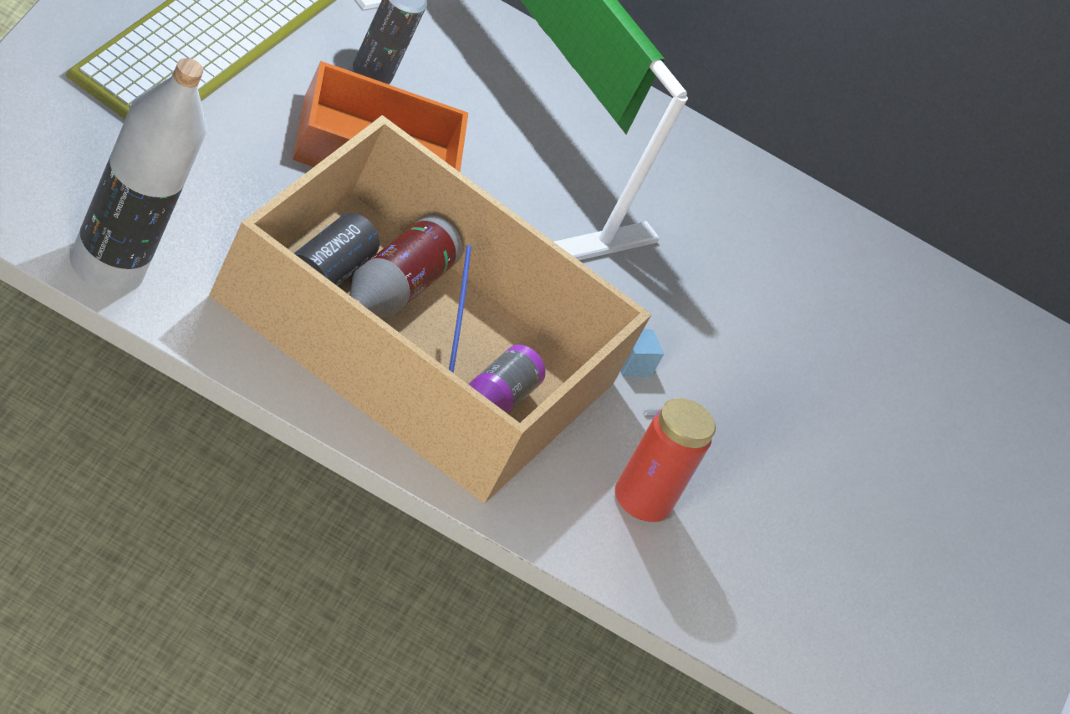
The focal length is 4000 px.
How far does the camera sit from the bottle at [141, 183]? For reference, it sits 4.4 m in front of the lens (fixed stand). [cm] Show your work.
Depth: about 440.0 cm (from the question)
So the depth is 440.0 cm.
